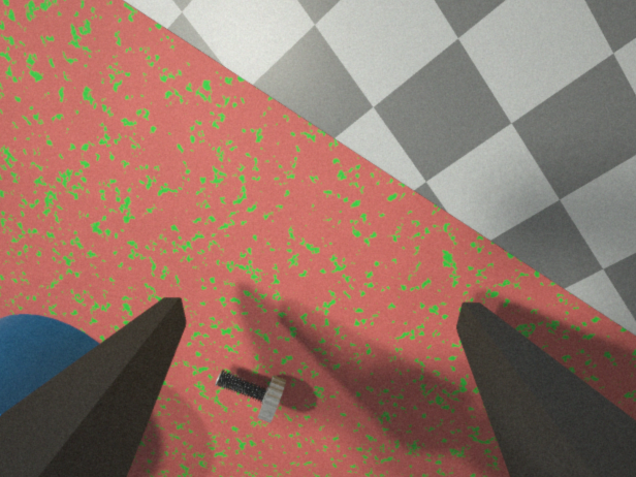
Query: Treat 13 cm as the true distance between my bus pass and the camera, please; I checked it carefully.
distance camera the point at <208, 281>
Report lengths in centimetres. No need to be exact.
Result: 16 cm.
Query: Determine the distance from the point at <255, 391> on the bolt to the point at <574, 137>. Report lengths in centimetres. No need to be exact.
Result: 16 cm.
